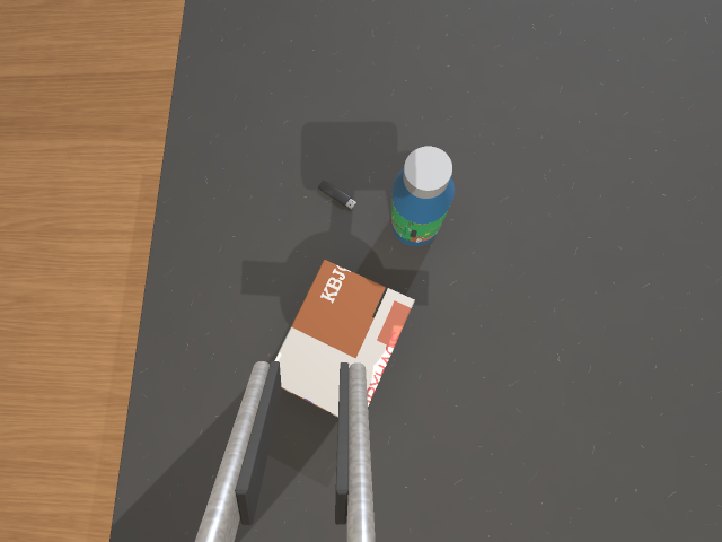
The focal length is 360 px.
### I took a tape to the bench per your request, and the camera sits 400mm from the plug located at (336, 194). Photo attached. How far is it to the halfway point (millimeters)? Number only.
200

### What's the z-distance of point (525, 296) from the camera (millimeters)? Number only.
370

